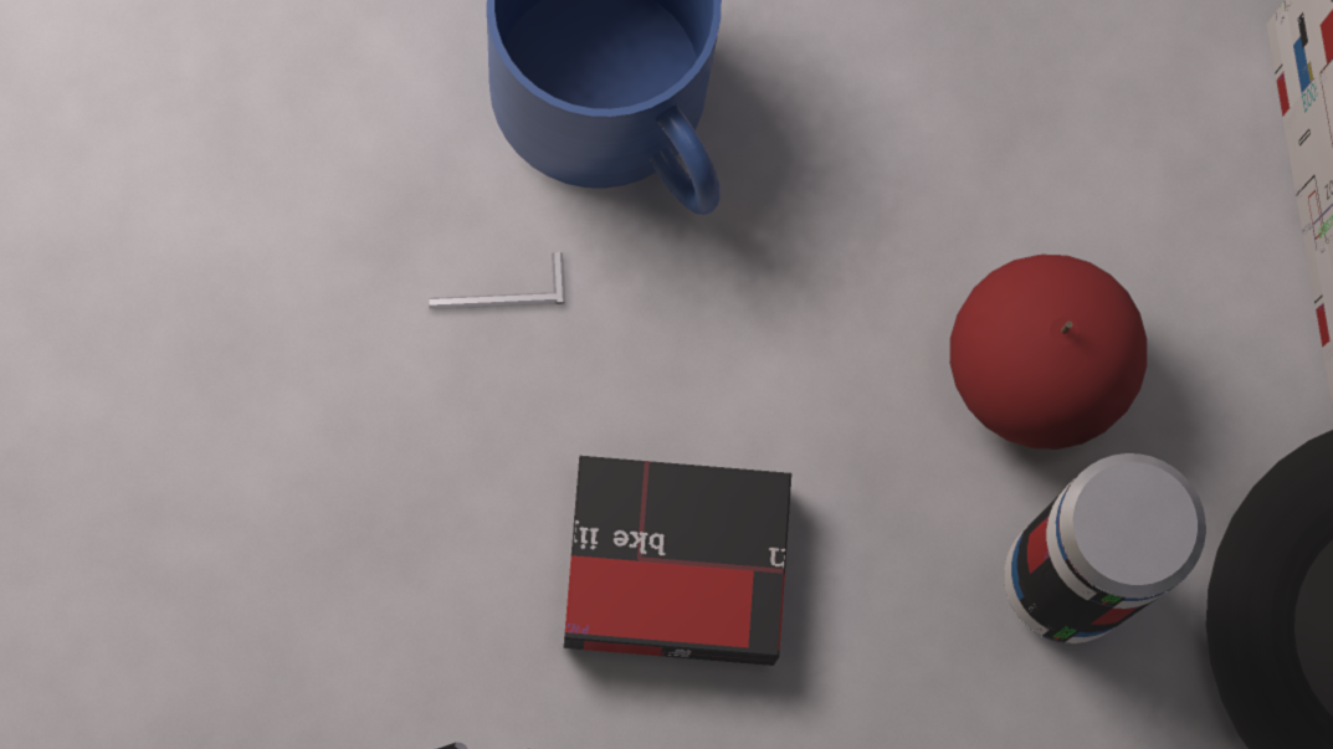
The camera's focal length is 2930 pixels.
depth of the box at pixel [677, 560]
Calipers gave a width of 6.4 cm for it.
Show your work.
Real span = 6.4 cm (from the question)
Edges: (572, 551), (784, 569)
Apparent span = √((784 − 572)² + (569 − 551)²) = 213 px
Distance from the camera = focal length × real span / apparent span = 2930 × 6.4 / 213 = 88.0 cm
